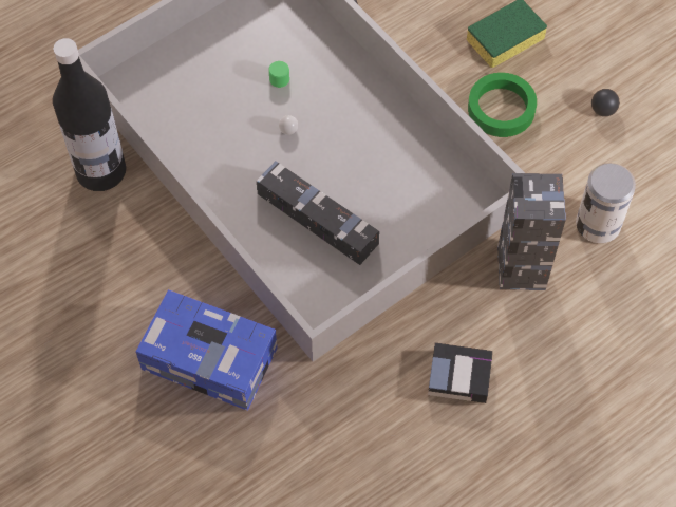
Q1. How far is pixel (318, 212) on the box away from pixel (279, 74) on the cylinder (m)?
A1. 0.26 meters

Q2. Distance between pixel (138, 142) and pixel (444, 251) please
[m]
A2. 0.48 meters

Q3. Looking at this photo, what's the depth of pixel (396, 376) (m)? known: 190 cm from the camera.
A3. 1.9 meters

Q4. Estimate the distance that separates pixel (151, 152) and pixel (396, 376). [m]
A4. 0.49 meters

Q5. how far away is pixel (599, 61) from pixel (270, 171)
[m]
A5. 0.56 meters

